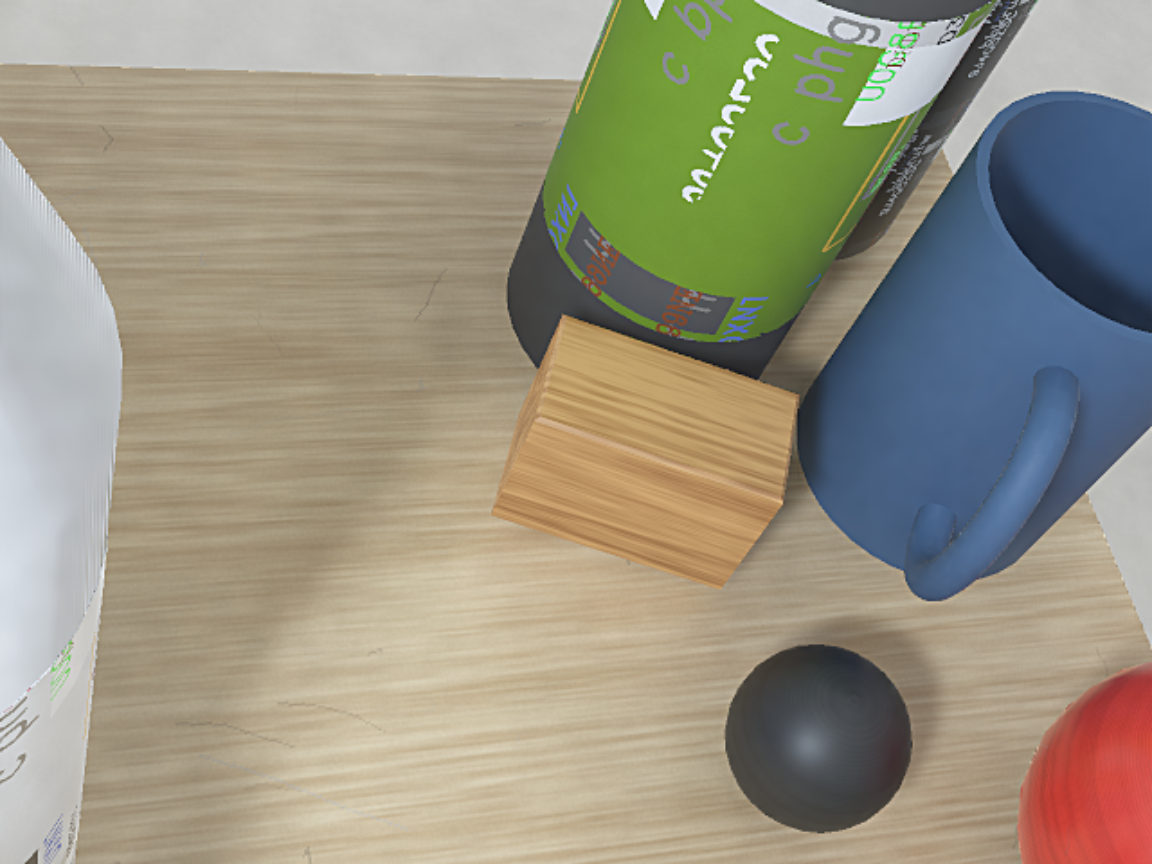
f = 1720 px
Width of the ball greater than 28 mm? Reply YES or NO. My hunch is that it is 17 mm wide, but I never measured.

YES

